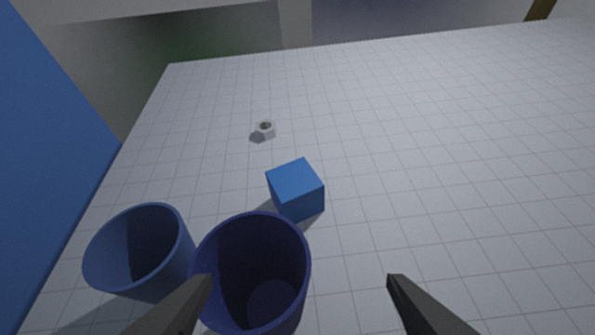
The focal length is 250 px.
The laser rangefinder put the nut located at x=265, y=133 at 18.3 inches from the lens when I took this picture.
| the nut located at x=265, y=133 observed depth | 18.3 inches |
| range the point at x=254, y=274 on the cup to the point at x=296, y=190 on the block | 4.3 inches |
